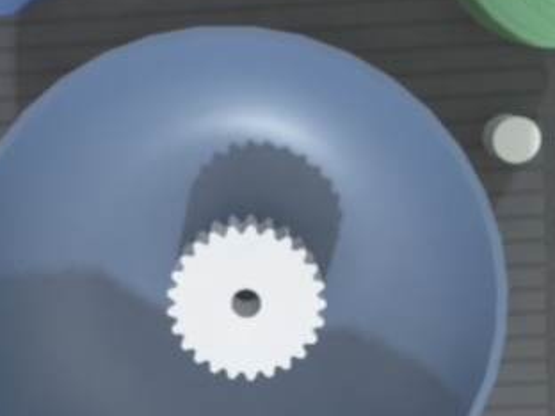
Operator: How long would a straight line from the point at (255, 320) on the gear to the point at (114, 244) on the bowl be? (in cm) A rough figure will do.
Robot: 6 centimetres
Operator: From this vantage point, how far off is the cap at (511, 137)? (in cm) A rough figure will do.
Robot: 26 centimetres
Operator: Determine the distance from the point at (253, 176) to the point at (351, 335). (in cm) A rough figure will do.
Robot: 7 centimetres
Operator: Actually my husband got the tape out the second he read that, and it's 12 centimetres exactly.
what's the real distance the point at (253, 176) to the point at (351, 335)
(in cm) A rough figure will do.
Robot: 12 centimetres
